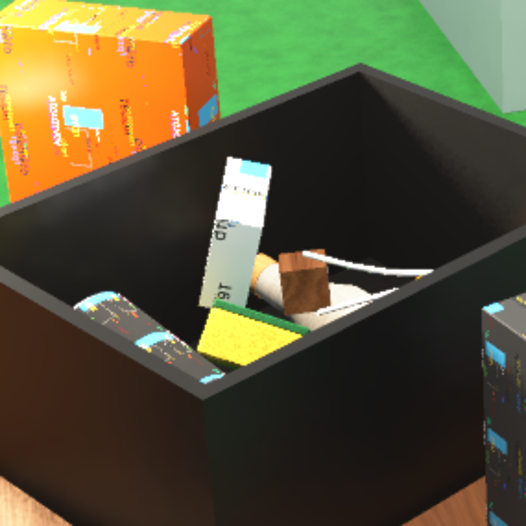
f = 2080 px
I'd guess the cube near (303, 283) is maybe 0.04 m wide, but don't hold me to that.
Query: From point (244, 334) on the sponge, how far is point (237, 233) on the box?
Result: Just about 0.1 m.
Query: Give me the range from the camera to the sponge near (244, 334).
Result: It's about 1.35 m away.
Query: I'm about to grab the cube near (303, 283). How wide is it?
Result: Maybe 0.03 m.
